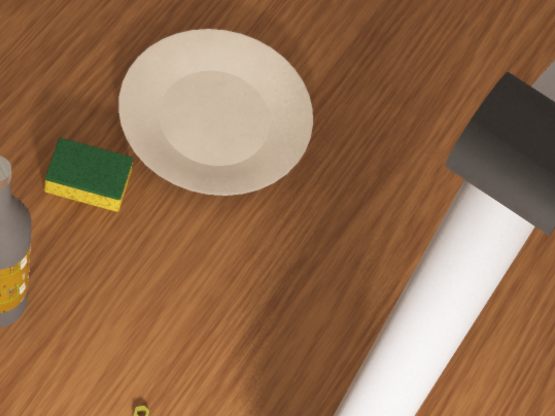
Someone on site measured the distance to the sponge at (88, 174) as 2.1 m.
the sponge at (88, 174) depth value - 2.1 m
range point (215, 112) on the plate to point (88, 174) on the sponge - 0.21 m
